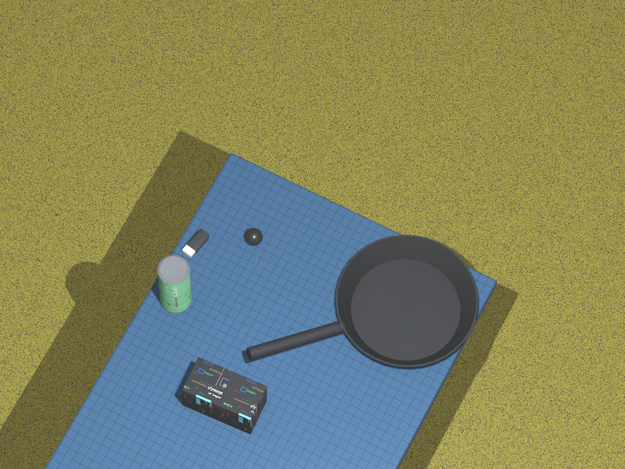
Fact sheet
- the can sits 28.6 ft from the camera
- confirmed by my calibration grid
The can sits 28.6 ft from the camera.
